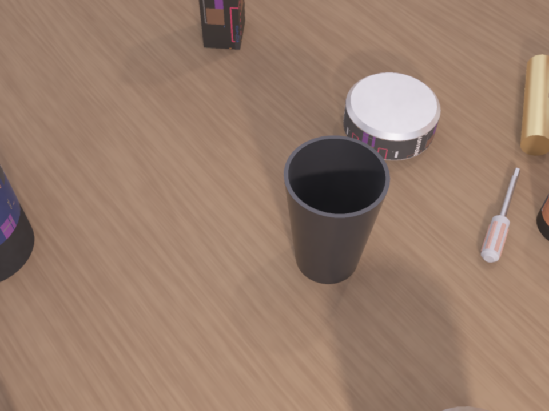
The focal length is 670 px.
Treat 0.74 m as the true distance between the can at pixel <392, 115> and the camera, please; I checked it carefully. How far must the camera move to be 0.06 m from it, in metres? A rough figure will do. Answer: 0.68 m
